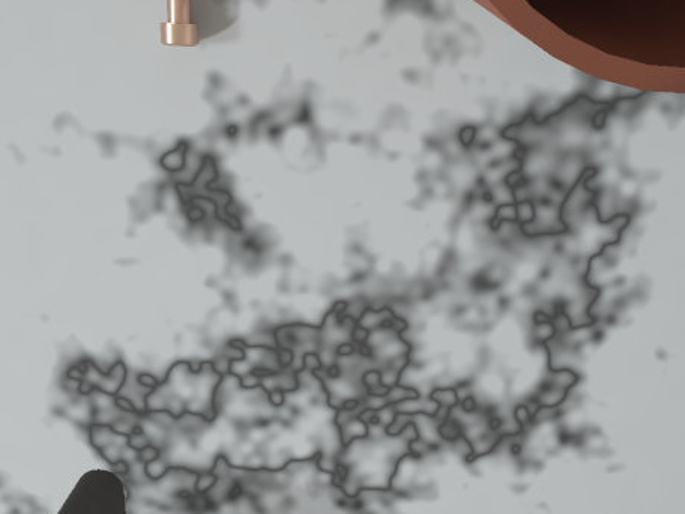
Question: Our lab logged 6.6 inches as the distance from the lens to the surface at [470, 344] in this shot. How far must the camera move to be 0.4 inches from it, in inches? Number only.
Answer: 6.2

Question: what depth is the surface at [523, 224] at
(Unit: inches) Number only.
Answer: 6.3

